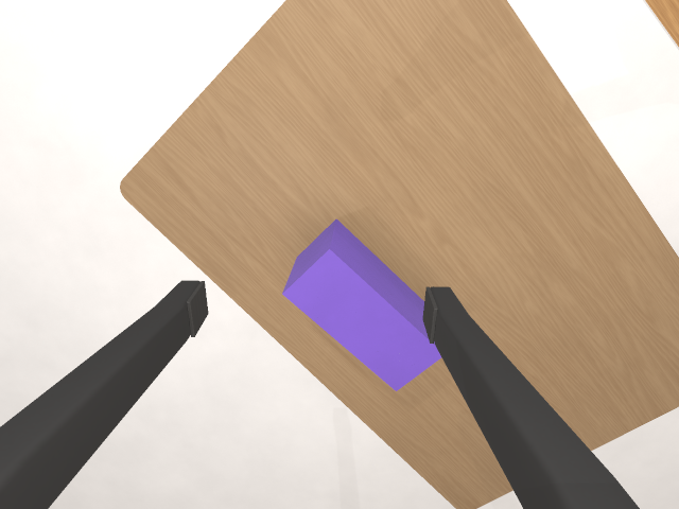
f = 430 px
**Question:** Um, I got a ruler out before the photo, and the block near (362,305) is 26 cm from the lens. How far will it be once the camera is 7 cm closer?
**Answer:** Going by the figure you gave, it's 19 cm.

